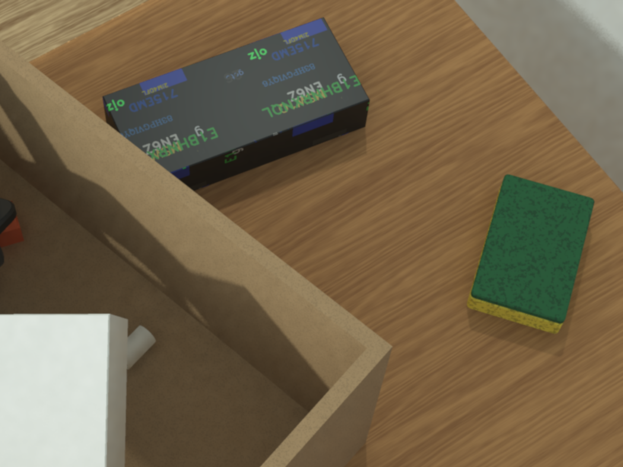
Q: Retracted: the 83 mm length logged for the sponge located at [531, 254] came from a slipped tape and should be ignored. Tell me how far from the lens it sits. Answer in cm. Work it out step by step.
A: Real span ~ 10.3 cm
Opposite edges: (513, 321), (551, 186)
Span in the image = sqrt((551 - 513)**2 + (321 - 186)**2) = 140 px
Focal length ~ 1370 px
Distance = focal length * real span / span in the image = 1370 * 10.3 / 140 = 100.8 cm
